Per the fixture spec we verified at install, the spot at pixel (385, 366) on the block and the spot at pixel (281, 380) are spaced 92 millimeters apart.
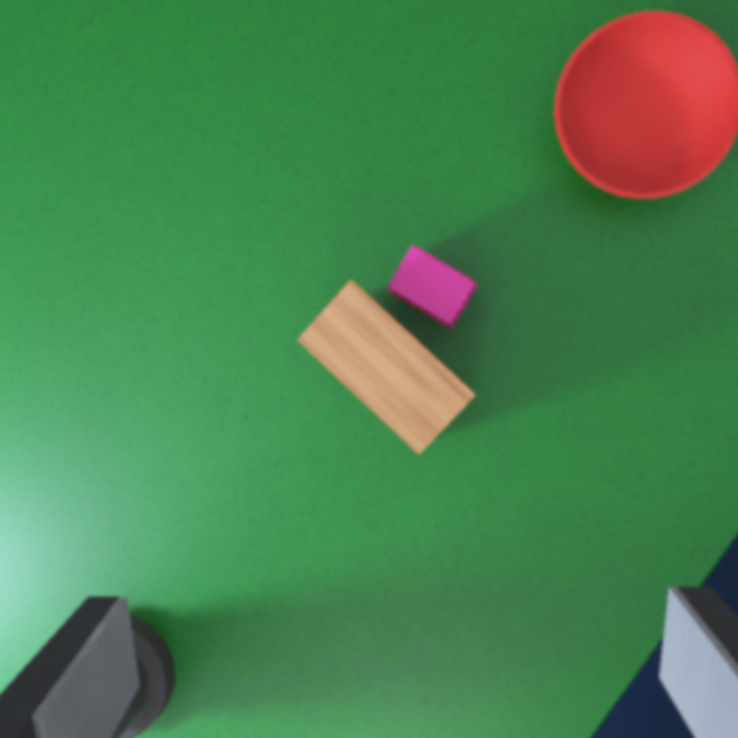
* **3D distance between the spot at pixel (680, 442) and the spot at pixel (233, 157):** 296 millimeters
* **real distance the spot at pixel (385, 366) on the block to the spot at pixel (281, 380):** 92 millimeters
